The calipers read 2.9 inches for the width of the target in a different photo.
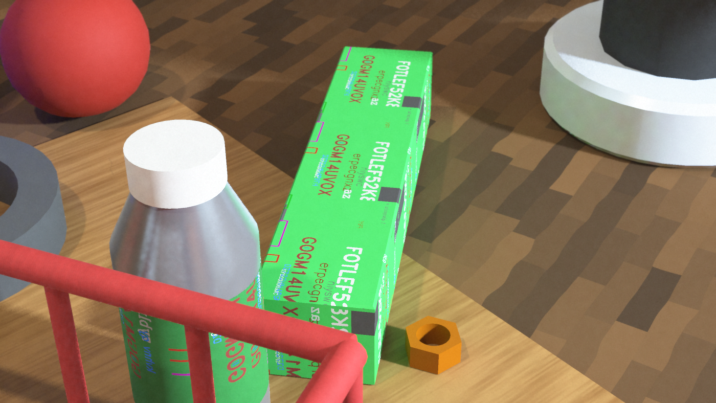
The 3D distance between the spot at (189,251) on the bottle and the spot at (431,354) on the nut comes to 4.5 inches.
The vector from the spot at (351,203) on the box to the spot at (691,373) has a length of 5.7 inches.
